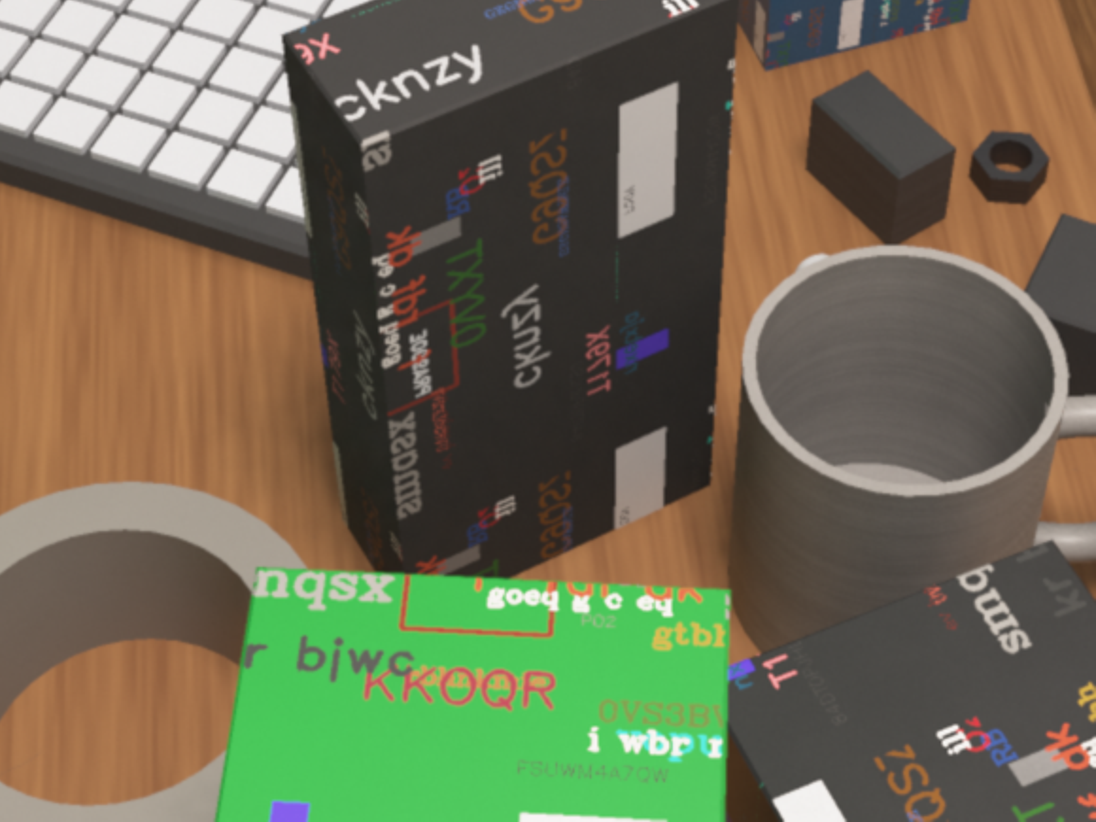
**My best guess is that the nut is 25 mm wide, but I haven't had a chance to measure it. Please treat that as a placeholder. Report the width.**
About 21 mm

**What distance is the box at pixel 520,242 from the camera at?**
About 580 mm

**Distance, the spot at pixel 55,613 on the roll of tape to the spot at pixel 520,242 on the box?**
About 161 mm

